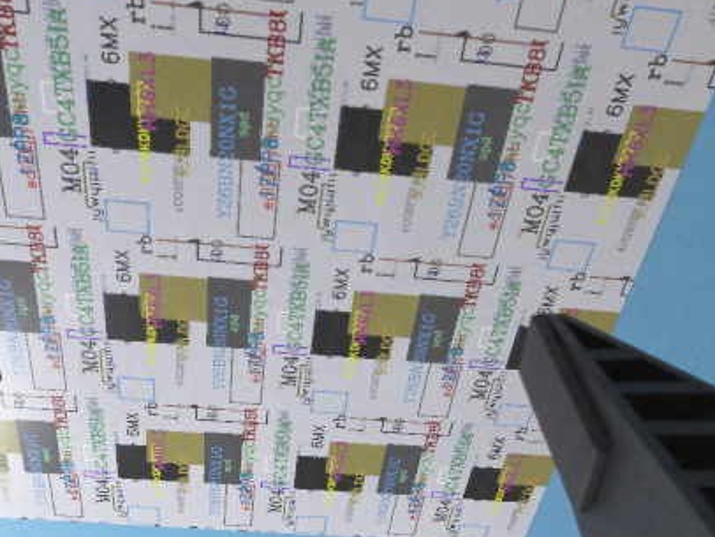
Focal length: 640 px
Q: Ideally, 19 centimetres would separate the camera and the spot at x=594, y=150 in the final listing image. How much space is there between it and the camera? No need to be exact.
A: That's 17 centimetres.
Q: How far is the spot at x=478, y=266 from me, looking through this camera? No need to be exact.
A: Around 18 centimetres.
